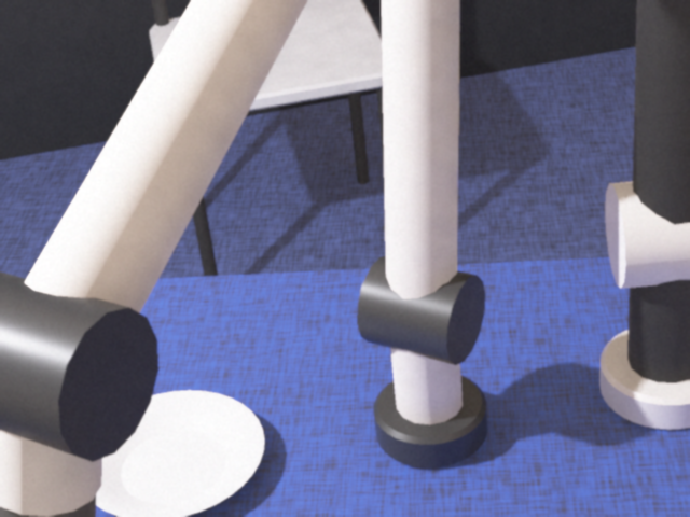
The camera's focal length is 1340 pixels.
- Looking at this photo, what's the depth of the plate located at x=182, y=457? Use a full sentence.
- The camera sees the plate located at x=182, y=457 at a depth of 1191 mm.
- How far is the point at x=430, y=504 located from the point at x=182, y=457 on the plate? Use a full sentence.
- The vector from the point at x=182, y=457 on the plate to the point at x=430, y=504 has a length of 229 mm.
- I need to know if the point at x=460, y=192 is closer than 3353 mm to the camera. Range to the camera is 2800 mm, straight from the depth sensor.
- Yes.
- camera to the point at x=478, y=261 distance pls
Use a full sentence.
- The point at x=478, y=261 has a depth from the camera of 2586 mm.
